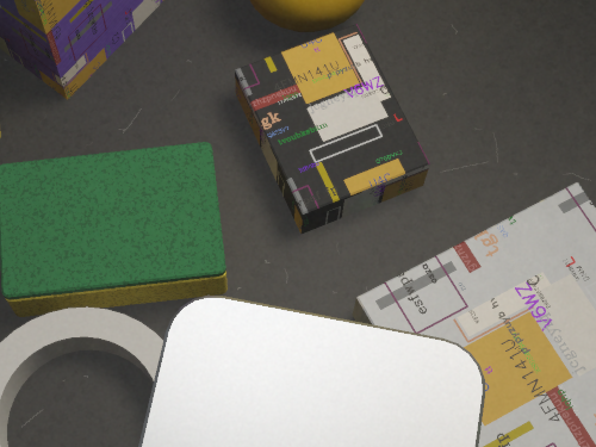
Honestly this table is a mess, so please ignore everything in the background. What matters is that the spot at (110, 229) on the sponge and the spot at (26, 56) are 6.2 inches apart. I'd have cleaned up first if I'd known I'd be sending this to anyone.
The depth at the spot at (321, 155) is 32.6 inches.
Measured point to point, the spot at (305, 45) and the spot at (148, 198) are 6.3 inches apart.
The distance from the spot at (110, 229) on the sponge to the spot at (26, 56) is 6.2 inches.
